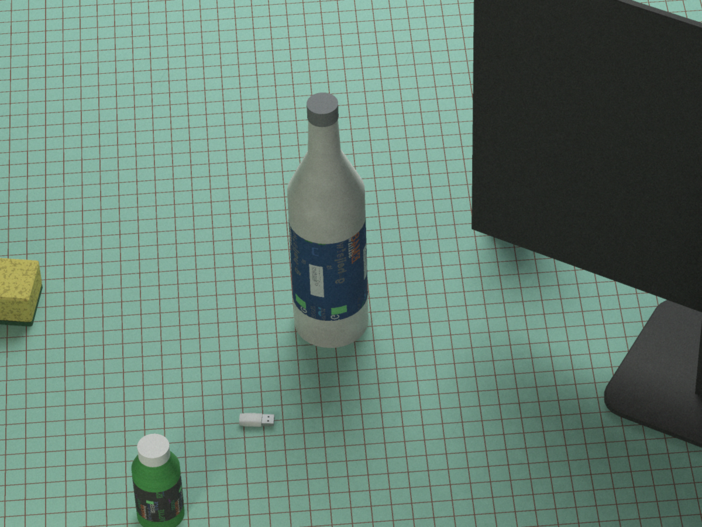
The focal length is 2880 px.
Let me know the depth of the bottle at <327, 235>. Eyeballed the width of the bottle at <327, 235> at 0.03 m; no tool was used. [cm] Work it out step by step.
Real size ≈ 7.5 cm
Edge pixels: (288, 221), (365, 218)
Size in pixels = √((365 − 288)² + (221 − 218)²) = 77 px
Depth = focal length × real size ÷ size in pixels = 2880 × 7.5 ÷ 77 = 280.5 cm
